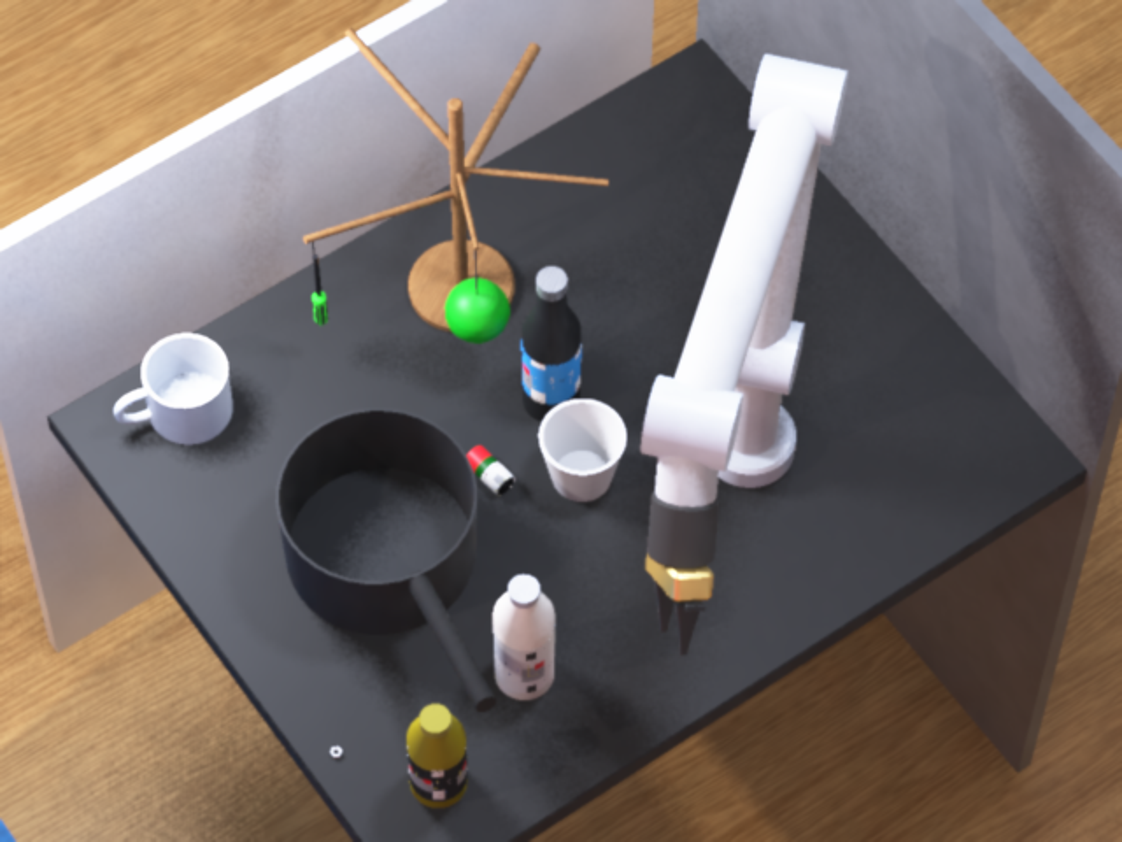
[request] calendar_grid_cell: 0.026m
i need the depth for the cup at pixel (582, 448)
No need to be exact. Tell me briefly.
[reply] 3.9m from the camera.
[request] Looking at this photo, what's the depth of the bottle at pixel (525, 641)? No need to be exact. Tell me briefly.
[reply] Maybe 3.6m.
